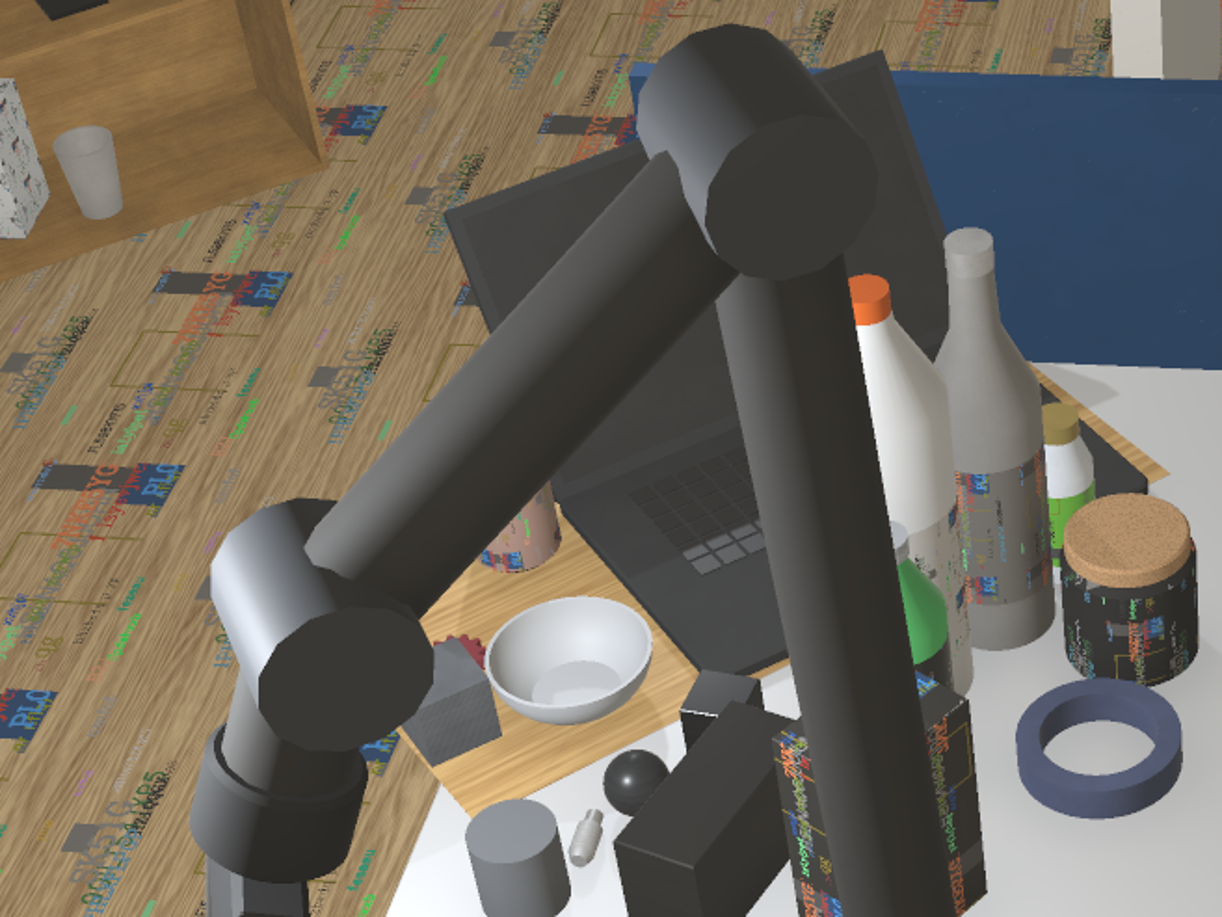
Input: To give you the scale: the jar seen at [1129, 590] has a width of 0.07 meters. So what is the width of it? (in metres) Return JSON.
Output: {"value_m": 0.07}
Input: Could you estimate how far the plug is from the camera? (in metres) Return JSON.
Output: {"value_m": 1.57}
